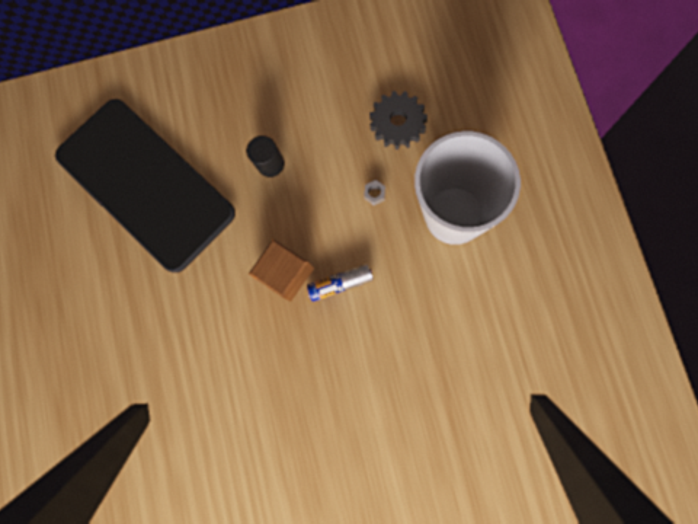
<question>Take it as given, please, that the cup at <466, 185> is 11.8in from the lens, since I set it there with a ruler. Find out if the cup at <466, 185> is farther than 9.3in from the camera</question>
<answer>yes</answer>
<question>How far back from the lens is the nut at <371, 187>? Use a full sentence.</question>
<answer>The camera is separated from the nut at <371, 187> by 12.2in.</answer>
